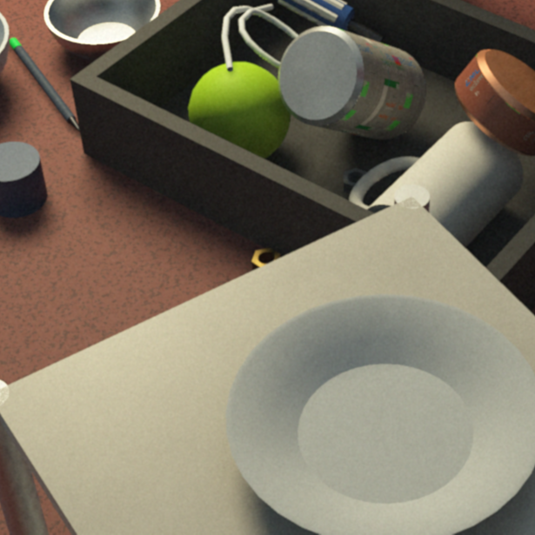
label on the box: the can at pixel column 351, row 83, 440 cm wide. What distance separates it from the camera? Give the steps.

440 cm can't be right, so I'll go by the picture.
True size ≈ 7.1 cm
Opposite edges: (340, 130), (363, 38)
Apparent size = √((363 - 340)² + (130 - 38)²) = 95 px
Focal length ≈ 1460 px
Distance = focal length · true size / apparent size = 1460 · 7.1 / 95 = 109.1 cm
